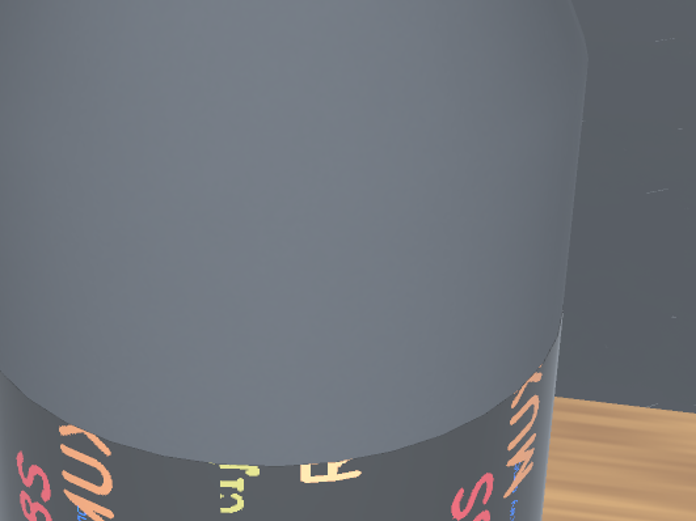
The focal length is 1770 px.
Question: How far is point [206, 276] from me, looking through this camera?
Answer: roughly 18.9 centimeters

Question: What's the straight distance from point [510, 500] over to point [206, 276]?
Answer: roughly 5.8 centimeters

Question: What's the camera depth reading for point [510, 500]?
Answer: roughly 22.5 centimeters

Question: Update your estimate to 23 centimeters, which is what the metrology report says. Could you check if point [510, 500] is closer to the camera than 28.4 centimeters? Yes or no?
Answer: yes

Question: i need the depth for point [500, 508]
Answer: roughly 22.8 centimeters

